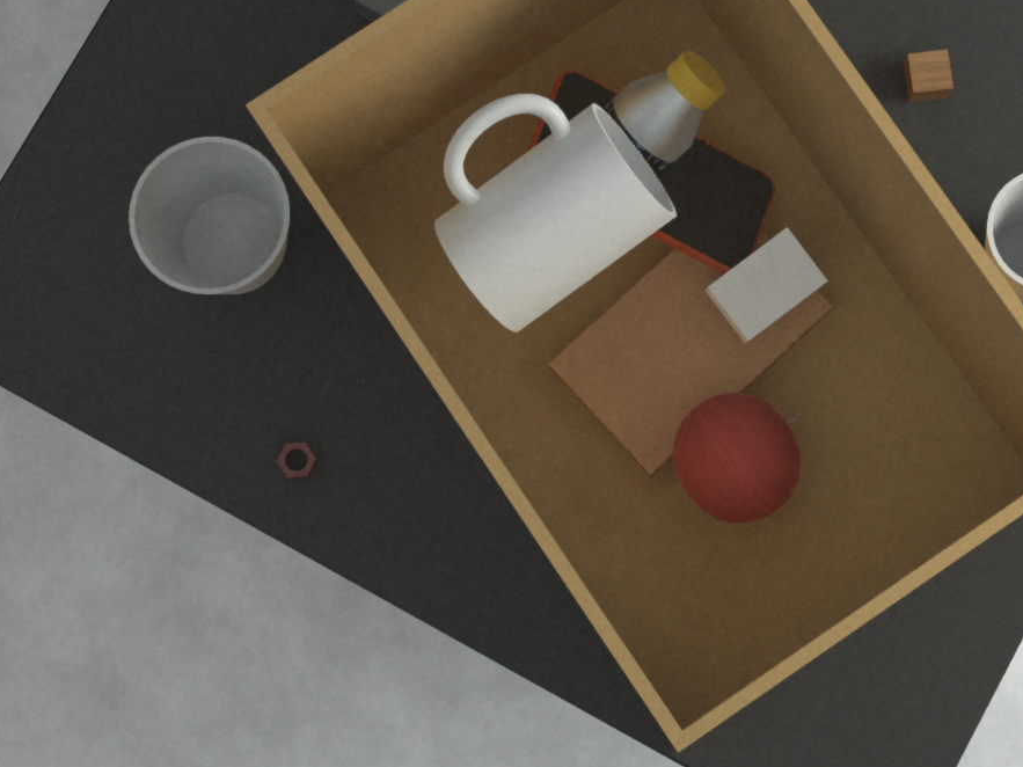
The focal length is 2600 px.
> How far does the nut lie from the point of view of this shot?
1.46 metres.
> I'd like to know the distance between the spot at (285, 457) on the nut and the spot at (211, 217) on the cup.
They're about 0.15 metres apart.
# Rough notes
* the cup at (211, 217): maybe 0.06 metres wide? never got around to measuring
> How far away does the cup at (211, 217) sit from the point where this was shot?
Approximately 1.49 metres.
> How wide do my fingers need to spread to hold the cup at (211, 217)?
It measures about 0.09 metres.
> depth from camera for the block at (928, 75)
I'd estimate 1.49 metres.
